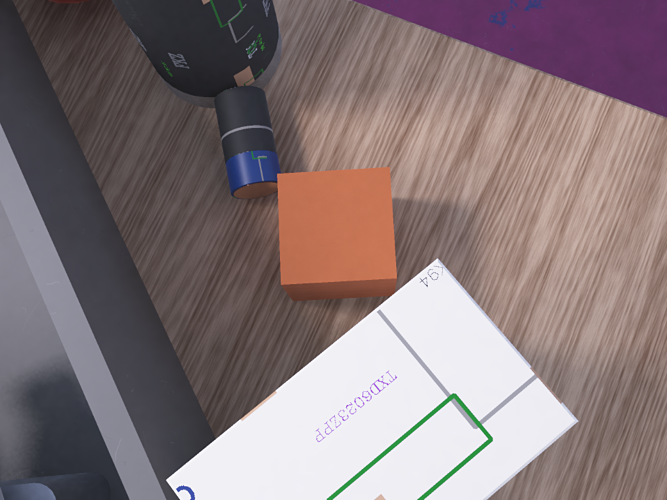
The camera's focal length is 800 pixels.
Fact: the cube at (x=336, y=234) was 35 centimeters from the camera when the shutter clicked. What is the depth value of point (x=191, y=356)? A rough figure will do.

Roughly 39 centimeters

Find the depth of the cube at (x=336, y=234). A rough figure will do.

35 centimeters

